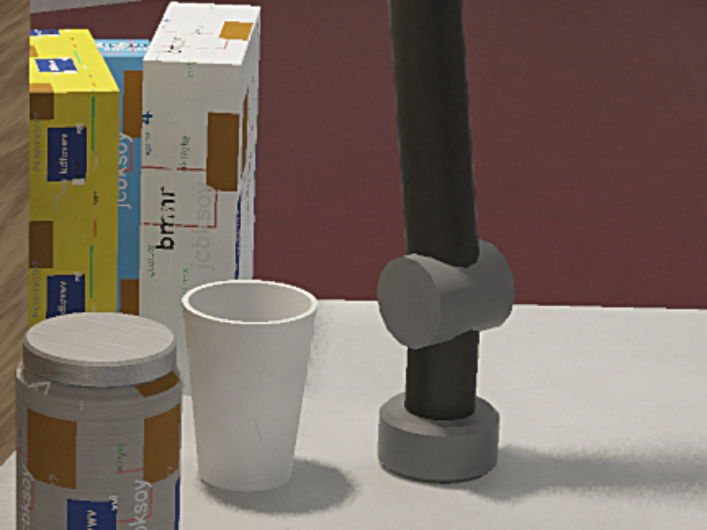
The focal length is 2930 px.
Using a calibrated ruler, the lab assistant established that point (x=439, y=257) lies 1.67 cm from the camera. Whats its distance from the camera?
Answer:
I think there's been a mix-up: it looks like 1.67m, not 1.67 cm.
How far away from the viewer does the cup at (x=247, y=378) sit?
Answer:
1.64m.
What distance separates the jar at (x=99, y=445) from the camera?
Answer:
1.52m.
